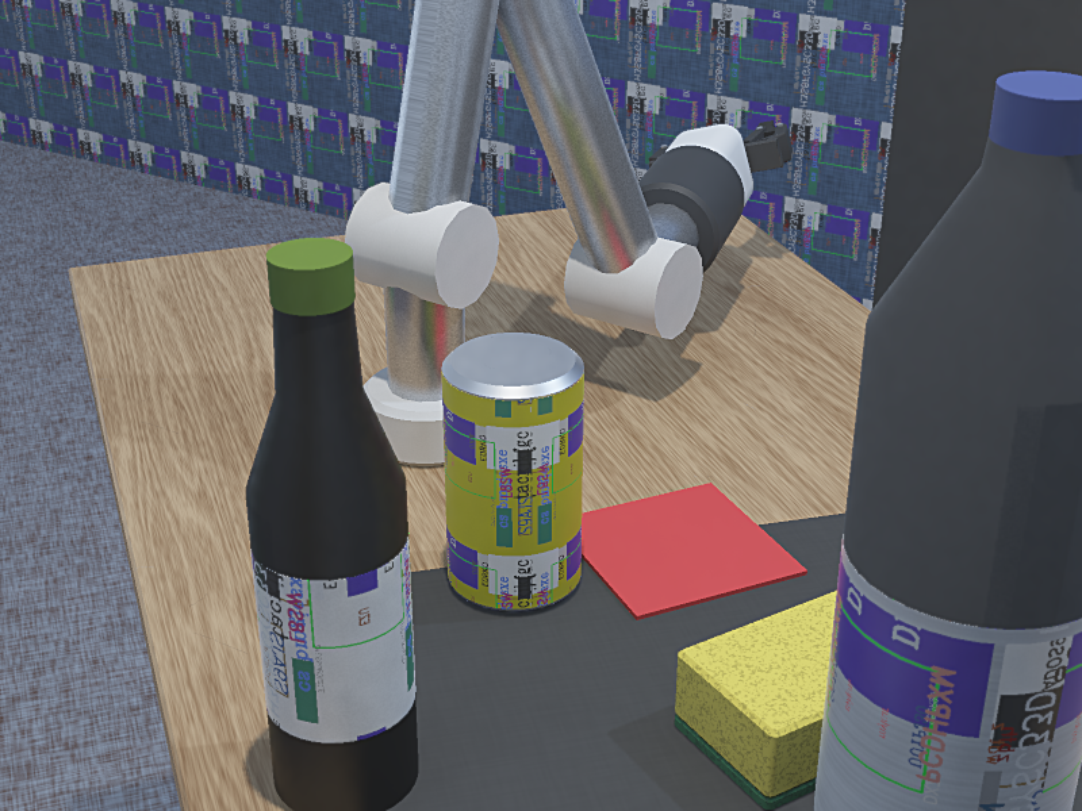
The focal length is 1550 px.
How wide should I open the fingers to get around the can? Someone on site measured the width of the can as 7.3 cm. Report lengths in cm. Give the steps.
Actual span = 7.3 cm, as given
There's nothing to calculate: the width is 7.3 cm.
